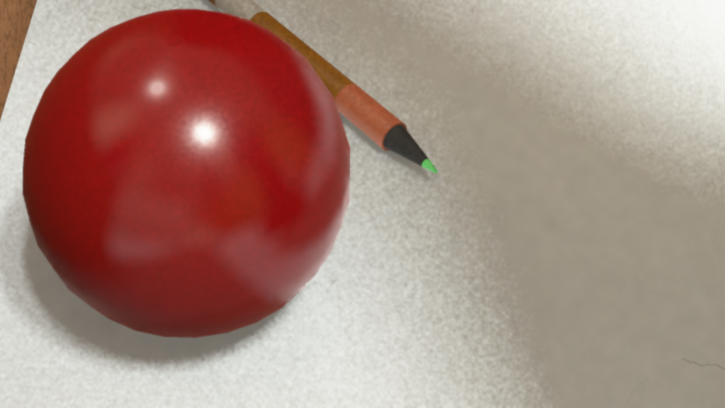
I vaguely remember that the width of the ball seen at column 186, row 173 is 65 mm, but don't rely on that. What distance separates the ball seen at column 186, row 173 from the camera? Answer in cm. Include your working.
Actual size ~ 5.3 cm
Opposite edges: (22, 173), (349, 173)
Apparent size = 349 - 22 = 327 px
Focal length ~ 1100 px
Distance from the camera = focal length * actual size / apparent size = 1100 * 5.3 / 327 = 17.8 cm
